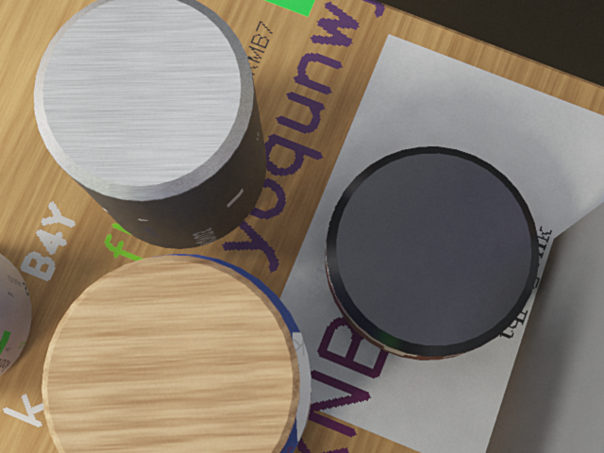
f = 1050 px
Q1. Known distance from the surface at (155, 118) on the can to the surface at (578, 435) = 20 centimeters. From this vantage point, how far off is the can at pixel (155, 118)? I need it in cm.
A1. The camera is separated from the can at pixel (155, 118) by 41.7 centimeters.

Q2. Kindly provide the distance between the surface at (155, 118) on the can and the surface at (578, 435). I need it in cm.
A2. The segment joining the surface at (155, 118) on the can and the surface at (578, 435) has a length of 20 centimeters.

